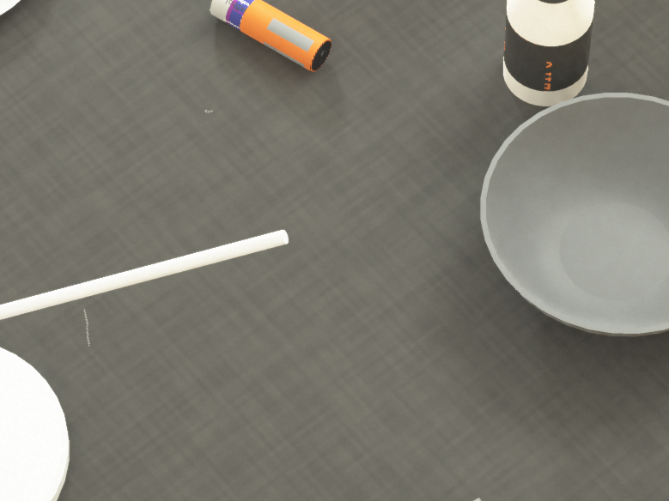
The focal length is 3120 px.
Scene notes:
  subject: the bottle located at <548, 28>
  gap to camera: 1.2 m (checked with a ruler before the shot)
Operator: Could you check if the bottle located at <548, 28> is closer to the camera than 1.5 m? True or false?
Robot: True
